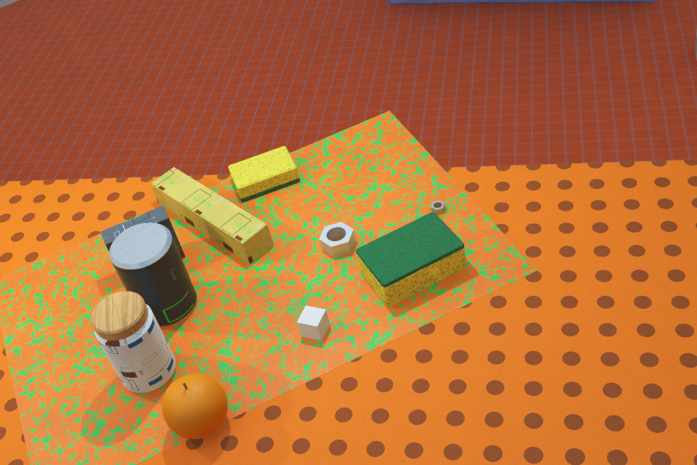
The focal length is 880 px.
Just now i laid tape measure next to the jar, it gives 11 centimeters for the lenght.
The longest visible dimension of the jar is 11 centimeters.
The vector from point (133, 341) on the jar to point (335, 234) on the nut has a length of 28 centimeters.
